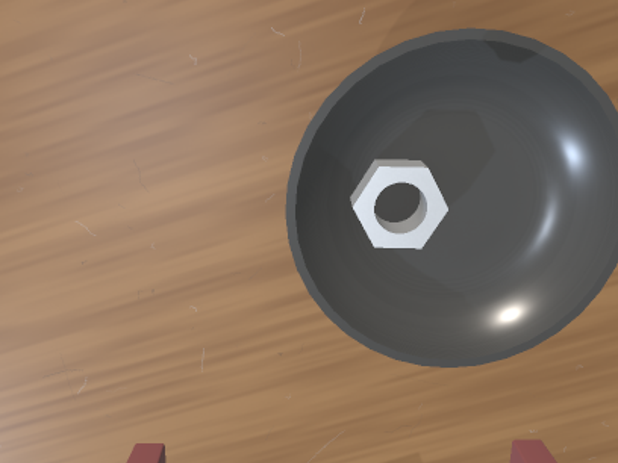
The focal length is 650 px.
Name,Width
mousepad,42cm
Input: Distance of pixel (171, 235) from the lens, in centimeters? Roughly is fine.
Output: approximately 22cm
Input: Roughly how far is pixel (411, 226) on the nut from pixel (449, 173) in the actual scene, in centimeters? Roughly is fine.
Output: approximately 2cm
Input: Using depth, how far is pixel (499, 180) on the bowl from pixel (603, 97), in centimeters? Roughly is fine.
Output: approximately 4cm
